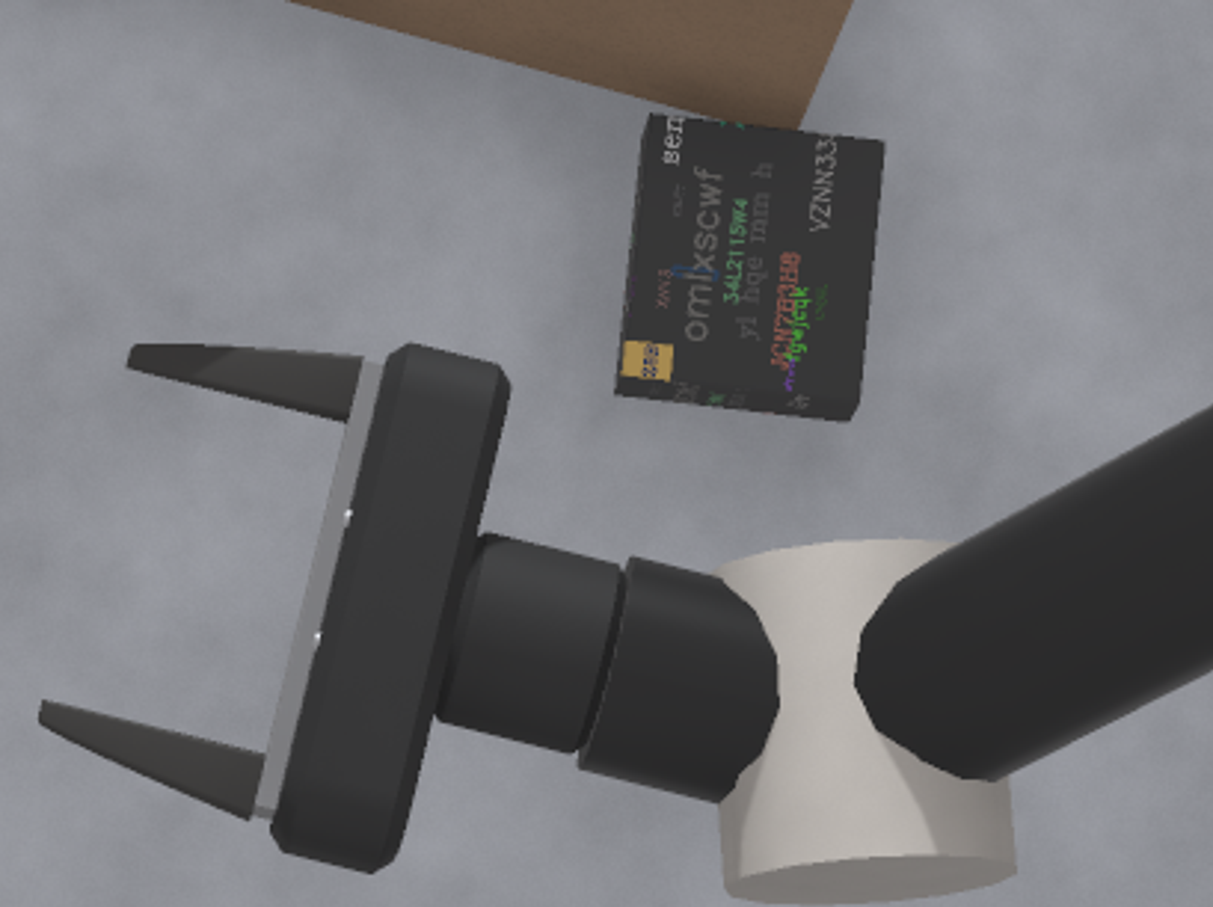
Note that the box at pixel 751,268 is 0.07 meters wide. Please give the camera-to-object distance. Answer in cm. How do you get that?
Real size = 7.0 cm (your figure)
Opposite edges: (628, 254), (870, 281)
Apparent size = sqrt((870 - 628)^2 + (281 - 254)^2) = 244 px
Focal length ≈ 6190 px
Distance = focal length * real size / apparent size = 6190 * 7.0 / 244 = 177.6 cm
